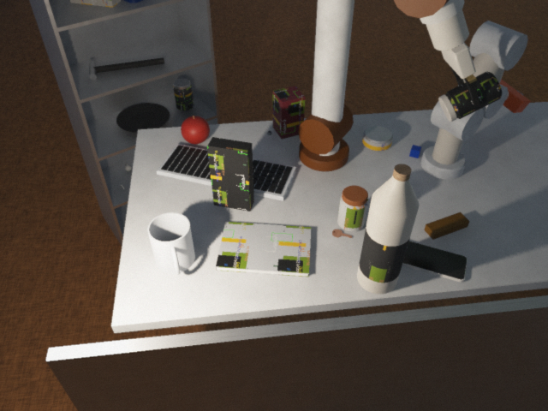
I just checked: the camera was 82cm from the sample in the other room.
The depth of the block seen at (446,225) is 116.9cm.
